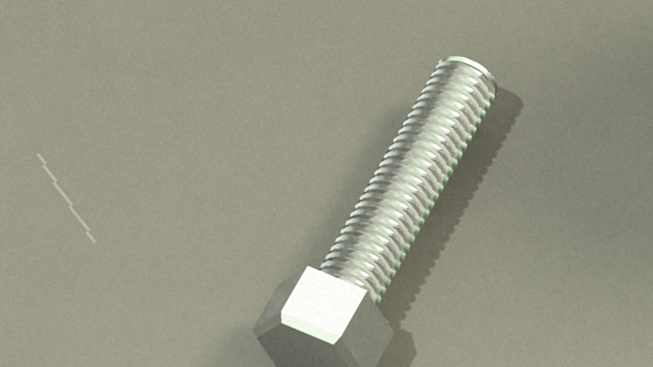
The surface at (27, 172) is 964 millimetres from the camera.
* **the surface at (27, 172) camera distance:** 964 millimetres
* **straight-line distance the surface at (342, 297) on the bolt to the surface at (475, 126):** 66 millimetres
